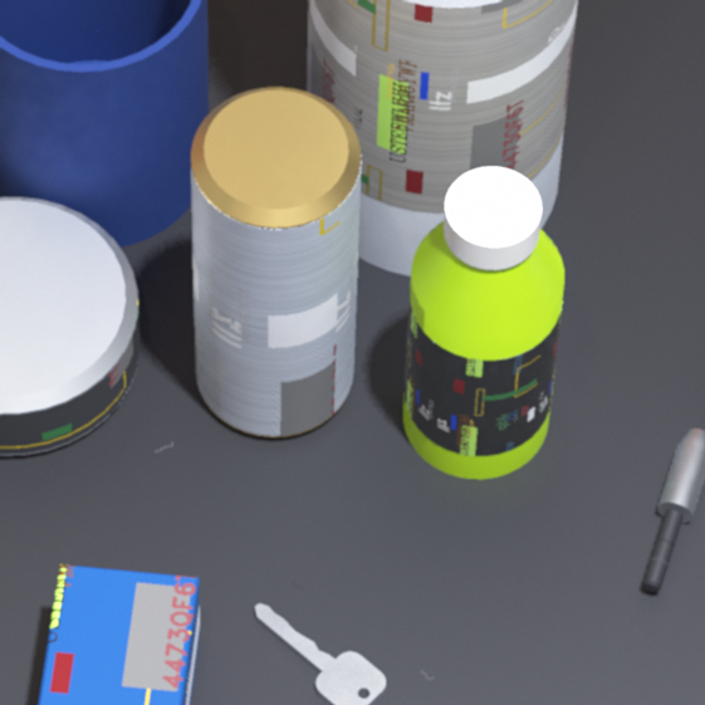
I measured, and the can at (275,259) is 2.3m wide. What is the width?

2.3m can't be right. It looks like about 0.05m.

